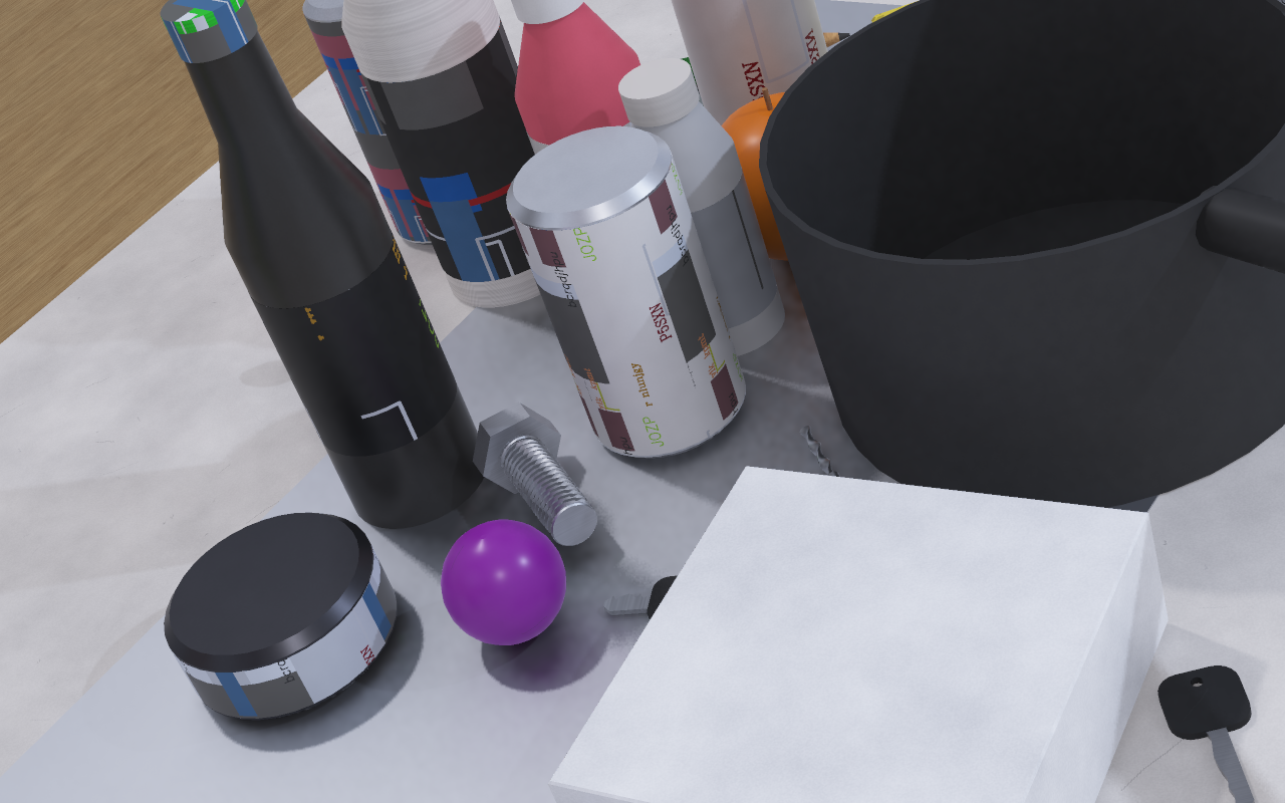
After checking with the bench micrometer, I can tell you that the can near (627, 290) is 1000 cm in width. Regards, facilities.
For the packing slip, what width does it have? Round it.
It looks closer to 6 cm, so I'd double-check that 1000 cm.
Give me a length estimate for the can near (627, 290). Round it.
Around 13 cm
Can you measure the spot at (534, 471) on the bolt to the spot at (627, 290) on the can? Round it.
Around 8 cm
